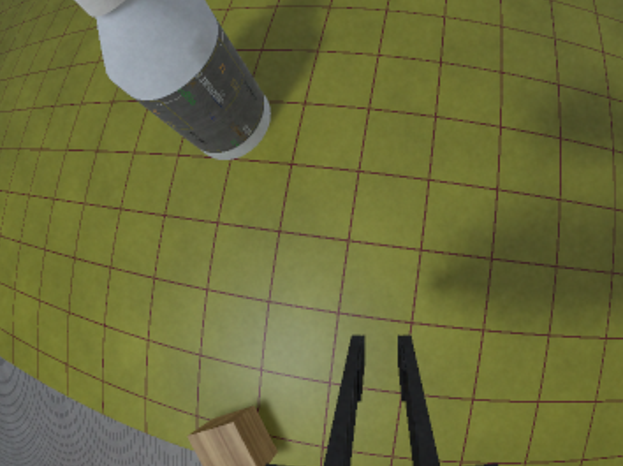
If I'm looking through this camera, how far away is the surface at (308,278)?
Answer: That's 24 centimeters.
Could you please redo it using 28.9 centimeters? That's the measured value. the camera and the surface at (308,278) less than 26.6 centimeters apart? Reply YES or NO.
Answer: NO
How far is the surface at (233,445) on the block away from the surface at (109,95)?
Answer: 36.1 centimeters
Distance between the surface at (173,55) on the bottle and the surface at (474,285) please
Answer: 25.2 centimeters
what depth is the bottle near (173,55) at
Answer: The camera is 18.2 centimeters from the bottle near (173,55).
